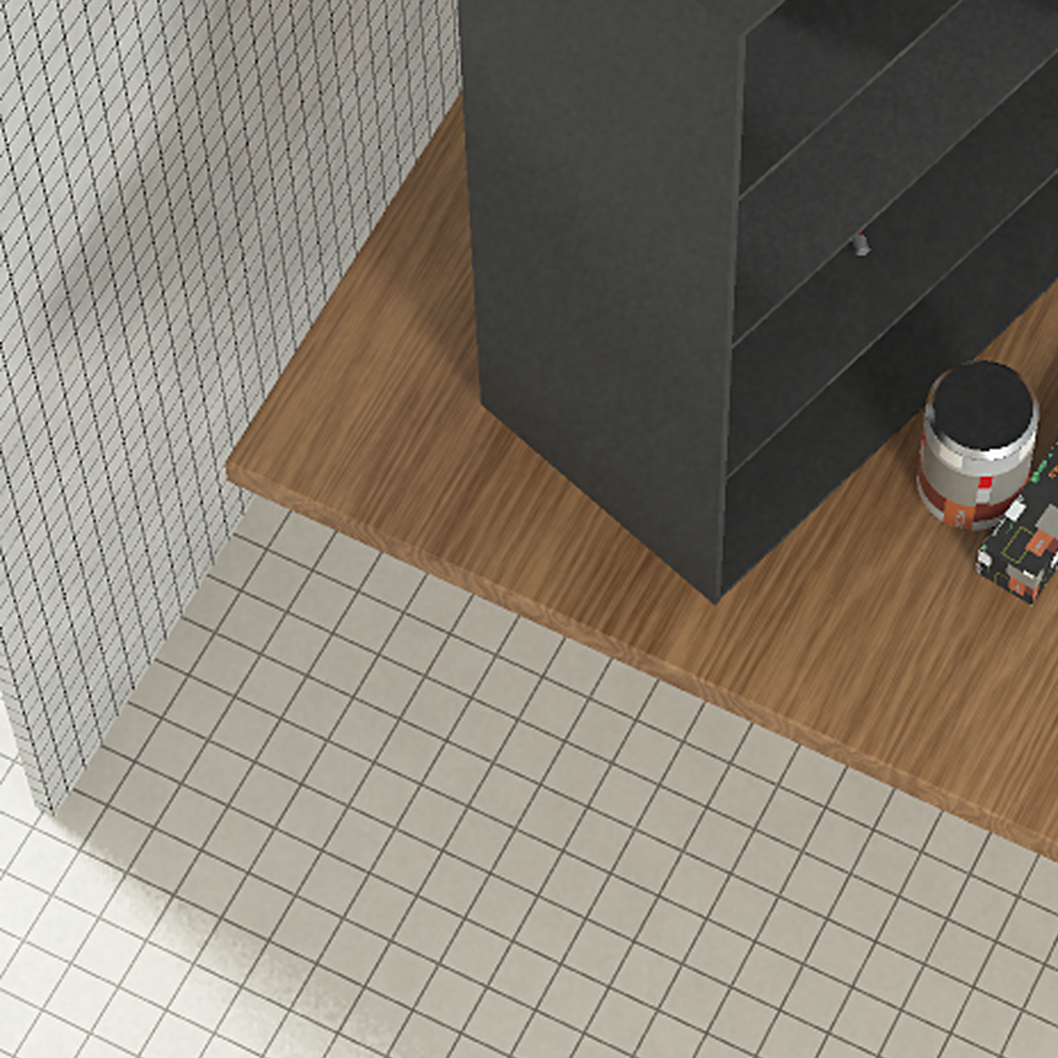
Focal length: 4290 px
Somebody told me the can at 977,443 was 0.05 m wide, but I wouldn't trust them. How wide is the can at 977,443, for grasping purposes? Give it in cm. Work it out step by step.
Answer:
Depth ≈ 280.4 cm
Endpoints: (923, 436), (1031, 454)
Apparent size = √((1031 - 923)² + (454 - 436)²) = 109 px
Physical size = depth × apparent size / focal length = 280.4 × 109 / 4290 = 7.1 cm
